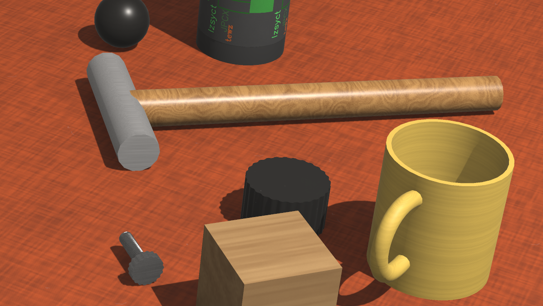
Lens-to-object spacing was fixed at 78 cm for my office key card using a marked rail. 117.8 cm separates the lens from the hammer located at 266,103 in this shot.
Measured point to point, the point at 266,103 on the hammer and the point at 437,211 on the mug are 24.9 cm apart.
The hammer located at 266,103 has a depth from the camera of 117.8 cm.
